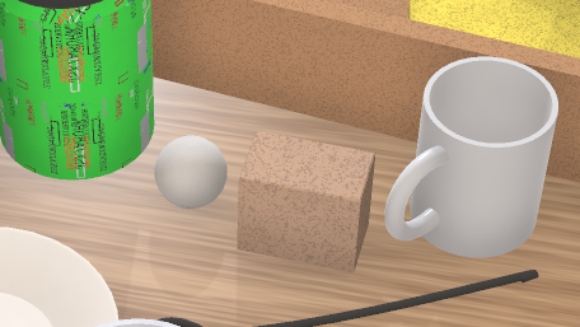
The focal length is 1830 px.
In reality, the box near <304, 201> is 0.07m wide.
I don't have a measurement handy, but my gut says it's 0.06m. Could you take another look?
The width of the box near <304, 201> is 0.07m.
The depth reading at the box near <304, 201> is 0.95m.
